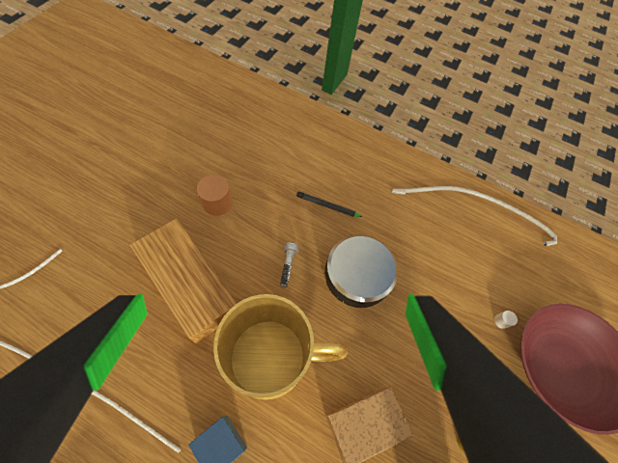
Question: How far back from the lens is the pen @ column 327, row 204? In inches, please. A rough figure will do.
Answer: 19

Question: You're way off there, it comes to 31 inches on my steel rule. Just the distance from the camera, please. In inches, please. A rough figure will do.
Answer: 31

